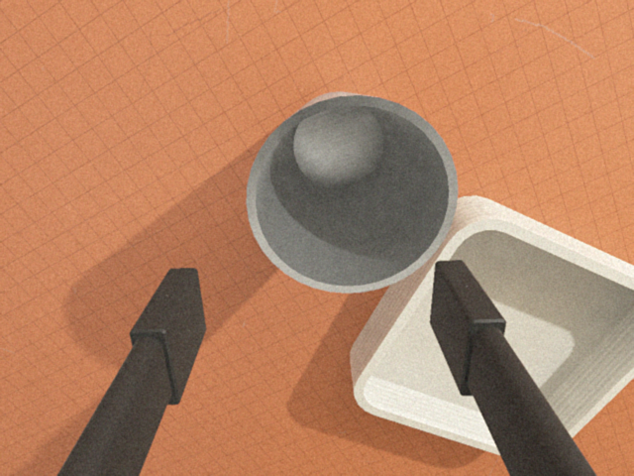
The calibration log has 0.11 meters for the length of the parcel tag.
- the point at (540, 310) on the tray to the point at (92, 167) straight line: 0.254 meters
